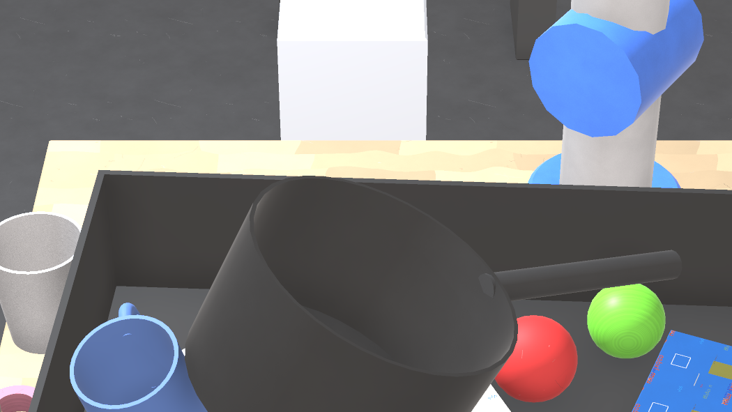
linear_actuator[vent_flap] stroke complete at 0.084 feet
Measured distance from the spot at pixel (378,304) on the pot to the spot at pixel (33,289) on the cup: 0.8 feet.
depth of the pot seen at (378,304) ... 3.9 feet.
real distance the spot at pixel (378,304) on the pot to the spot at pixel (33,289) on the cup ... 0.8 feet.
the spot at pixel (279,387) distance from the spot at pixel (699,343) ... 1.1 feet.
